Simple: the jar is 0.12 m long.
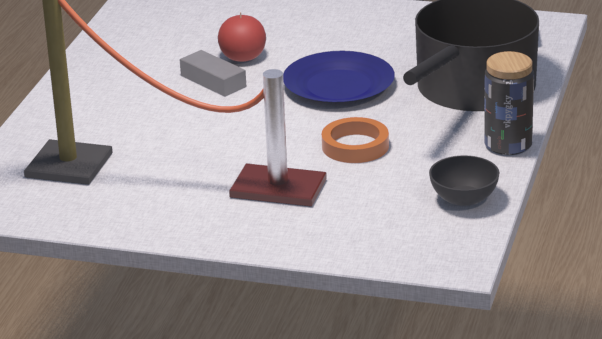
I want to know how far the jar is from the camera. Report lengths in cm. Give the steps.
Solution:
Actual span = 12.0 cm, as given
Edge pixels: (507, 154), (510, 51)
Apparent span = sqrt((510 - 507)**2 + (154 - 51)**2) = 103 px
Focal length ~ 1980 px
Depth = focal length * actual span / apparent span = 1980 * 12.0 / 103 = 230.7 cm
